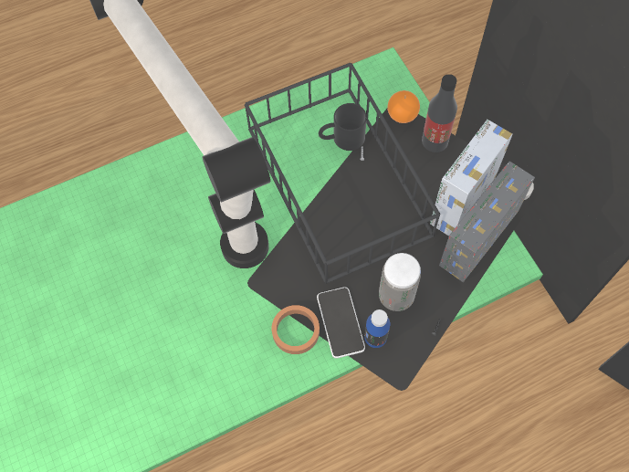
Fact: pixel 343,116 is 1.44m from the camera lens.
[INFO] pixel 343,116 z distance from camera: 1.44m.
